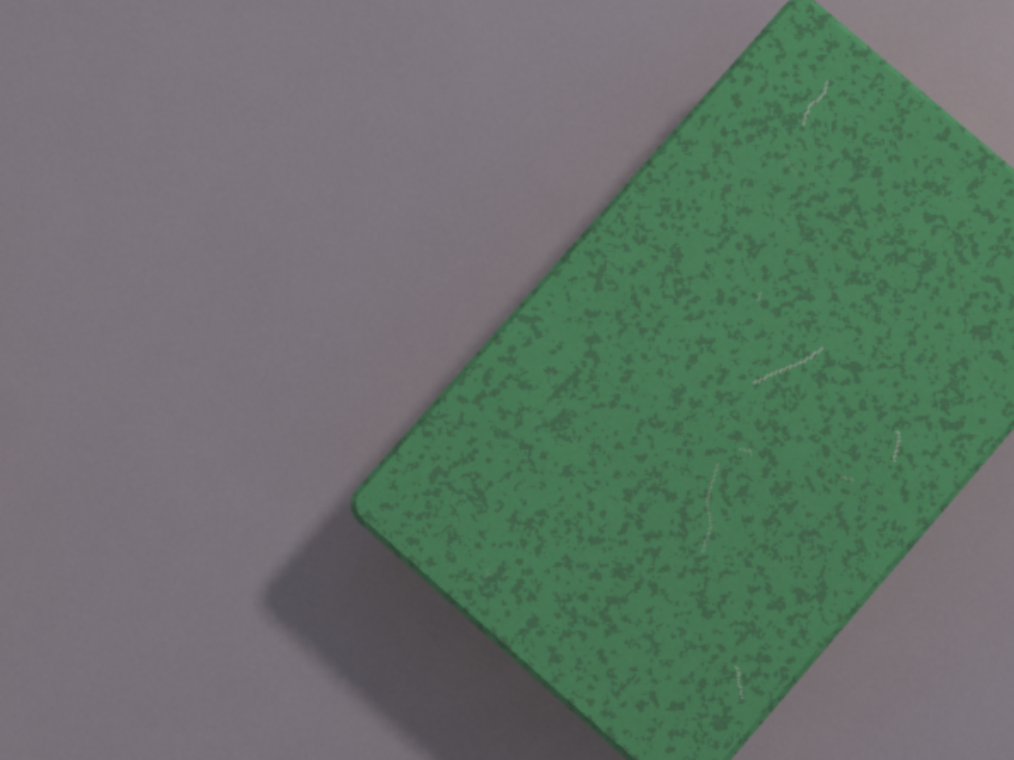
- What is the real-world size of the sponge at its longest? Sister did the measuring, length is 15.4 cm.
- That's given as 15.4 cm.
